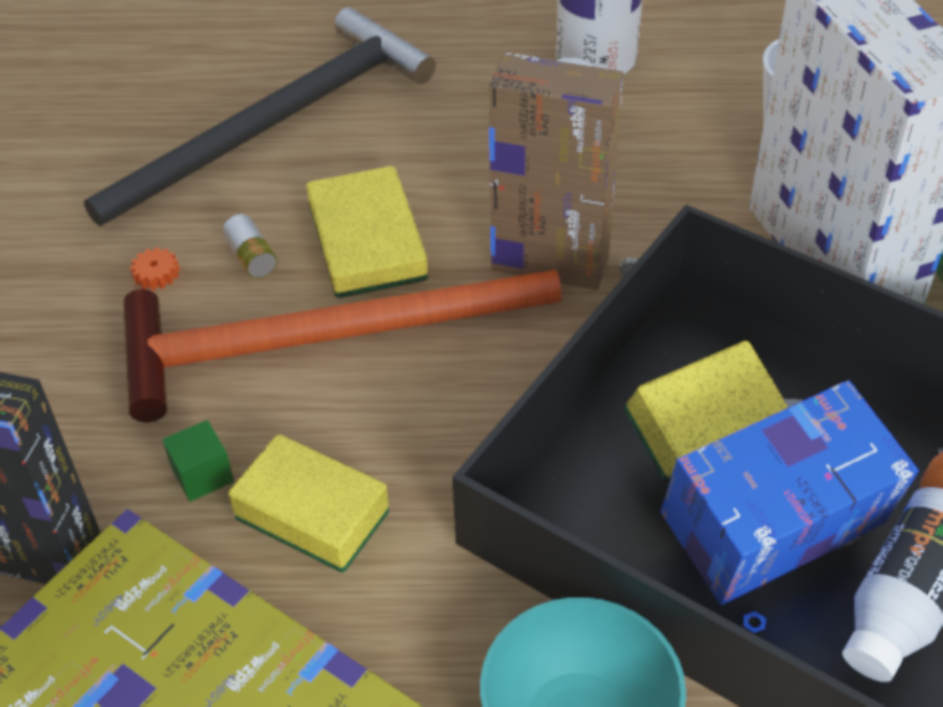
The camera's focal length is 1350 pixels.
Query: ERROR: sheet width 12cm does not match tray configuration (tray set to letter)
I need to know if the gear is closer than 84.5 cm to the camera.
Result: no
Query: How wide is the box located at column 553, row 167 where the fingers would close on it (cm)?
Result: about 9.1 cm
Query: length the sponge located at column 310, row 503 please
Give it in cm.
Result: about 9.4 cm
